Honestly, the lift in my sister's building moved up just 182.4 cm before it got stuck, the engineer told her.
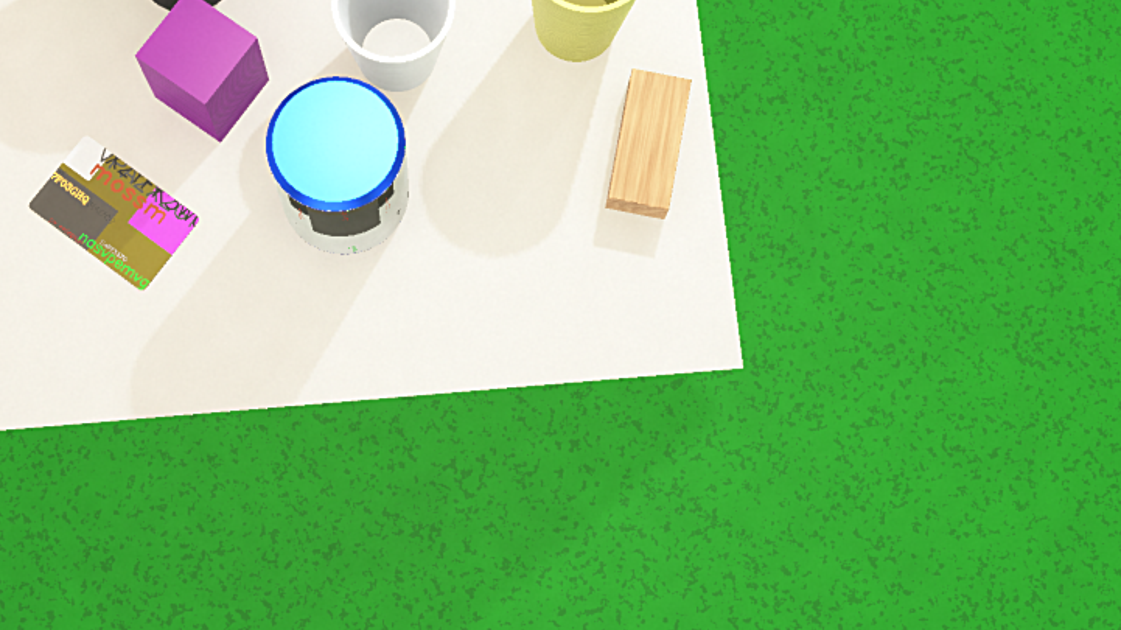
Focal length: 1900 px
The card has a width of 5.3 cm.
